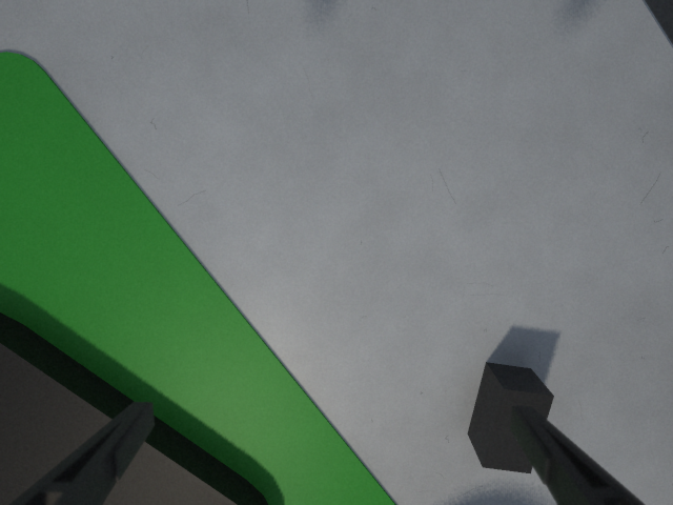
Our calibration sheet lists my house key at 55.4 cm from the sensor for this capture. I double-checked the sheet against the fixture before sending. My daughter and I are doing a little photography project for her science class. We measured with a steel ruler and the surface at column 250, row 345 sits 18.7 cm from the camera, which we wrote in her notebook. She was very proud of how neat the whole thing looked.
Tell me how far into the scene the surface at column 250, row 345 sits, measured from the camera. 18.7 cm.
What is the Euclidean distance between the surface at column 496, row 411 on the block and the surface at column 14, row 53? ~21.1 cm.
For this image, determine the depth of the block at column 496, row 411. ~17.4 cm.
